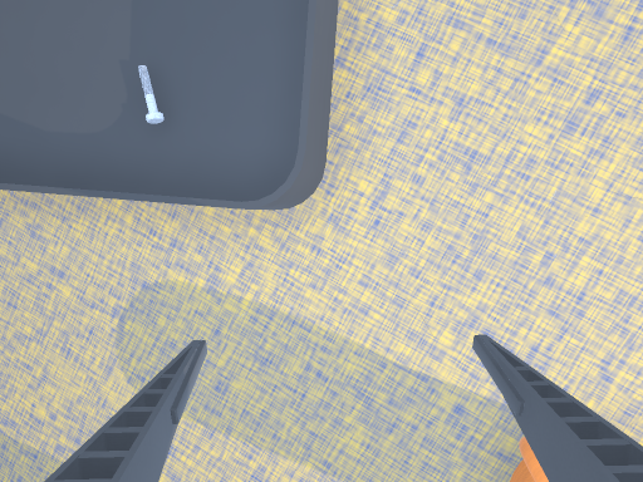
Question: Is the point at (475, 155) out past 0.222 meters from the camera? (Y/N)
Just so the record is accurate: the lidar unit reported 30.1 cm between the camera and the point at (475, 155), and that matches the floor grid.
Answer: Y

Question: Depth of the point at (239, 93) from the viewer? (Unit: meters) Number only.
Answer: 0.329

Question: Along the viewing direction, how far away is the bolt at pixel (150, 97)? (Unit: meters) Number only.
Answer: 0.334

